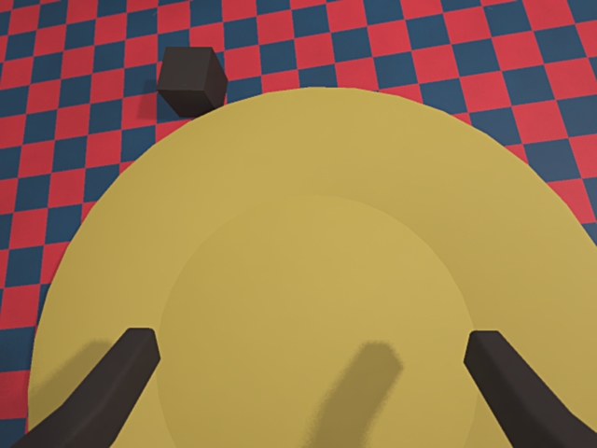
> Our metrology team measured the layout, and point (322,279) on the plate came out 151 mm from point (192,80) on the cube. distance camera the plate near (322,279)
about 195 mm
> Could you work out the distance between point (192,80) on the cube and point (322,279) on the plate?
151 mm
